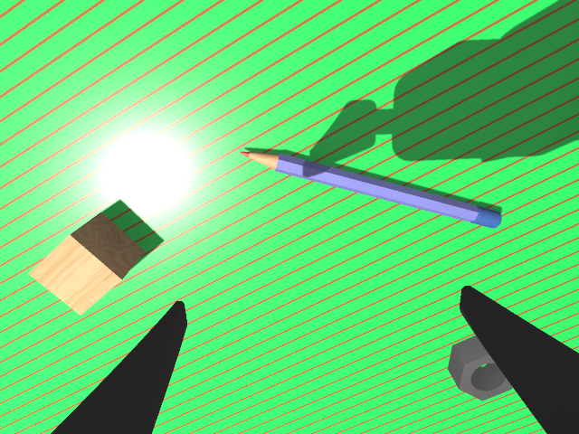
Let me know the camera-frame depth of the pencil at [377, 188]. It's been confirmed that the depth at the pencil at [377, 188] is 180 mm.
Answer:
180 mm
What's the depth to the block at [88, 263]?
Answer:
168 mm
